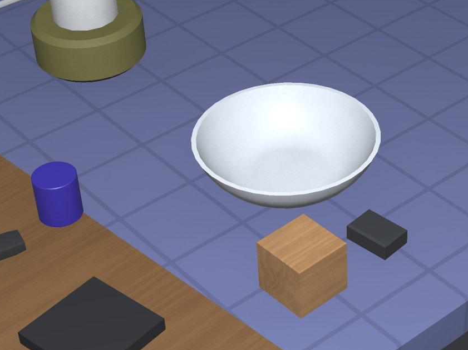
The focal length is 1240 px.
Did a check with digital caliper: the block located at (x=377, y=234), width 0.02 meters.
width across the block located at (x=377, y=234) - 0.02 meters
